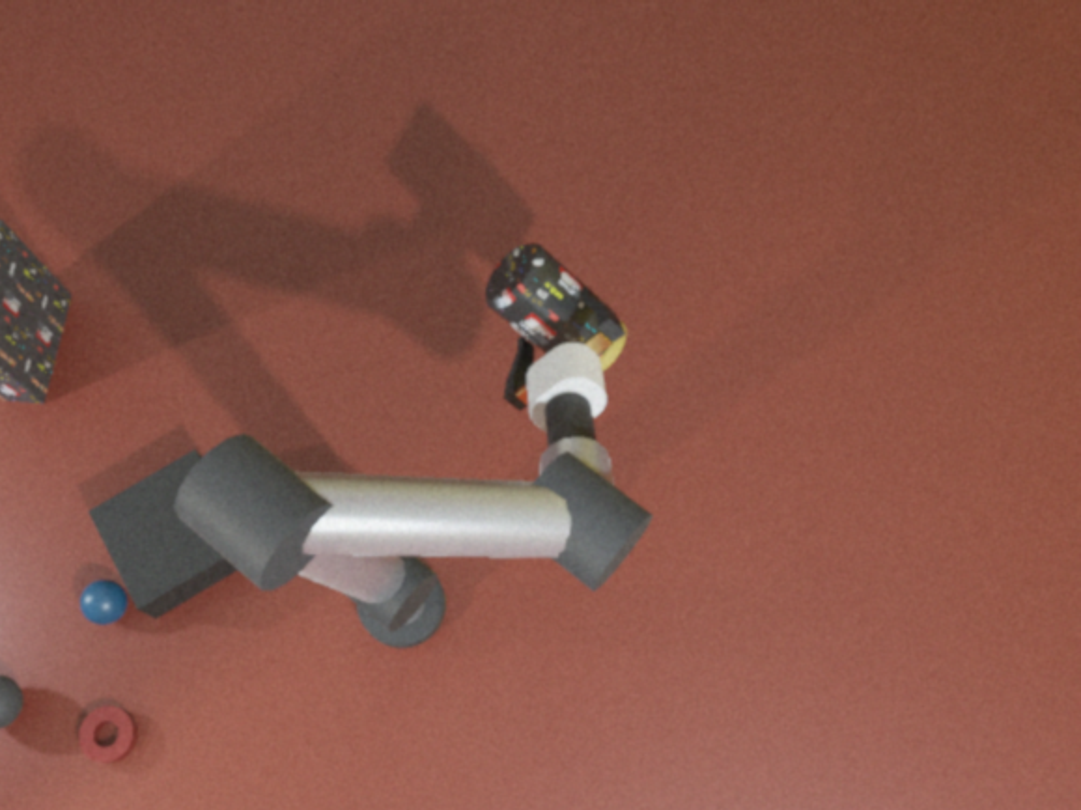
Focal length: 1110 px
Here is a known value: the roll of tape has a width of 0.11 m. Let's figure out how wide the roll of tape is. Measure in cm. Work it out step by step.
Actual span = 11.0 cm (from the question)
So the width is 11.0 cm.
